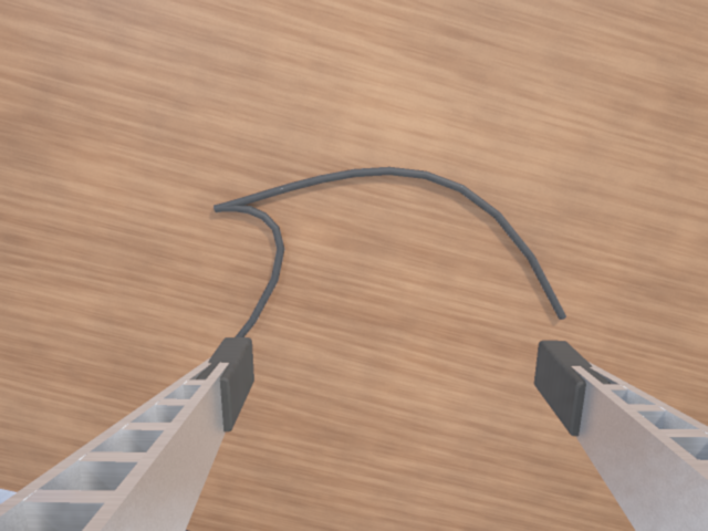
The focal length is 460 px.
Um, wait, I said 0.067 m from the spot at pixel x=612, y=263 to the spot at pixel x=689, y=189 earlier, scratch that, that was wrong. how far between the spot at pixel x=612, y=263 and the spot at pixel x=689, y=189 0.072 m.
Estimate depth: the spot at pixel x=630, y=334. 0.345 m.
